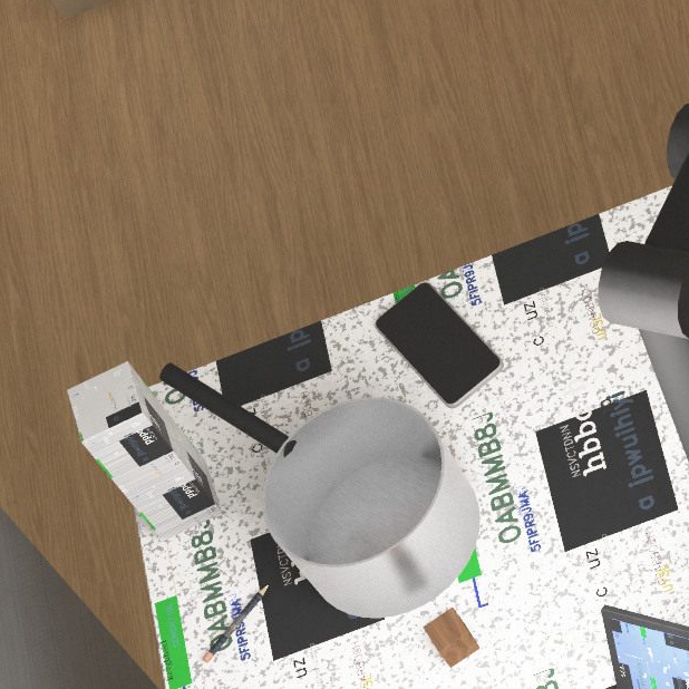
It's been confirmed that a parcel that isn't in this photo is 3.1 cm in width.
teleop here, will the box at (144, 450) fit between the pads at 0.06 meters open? No
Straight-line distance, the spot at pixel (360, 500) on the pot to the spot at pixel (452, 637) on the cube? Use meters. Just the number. 0.24
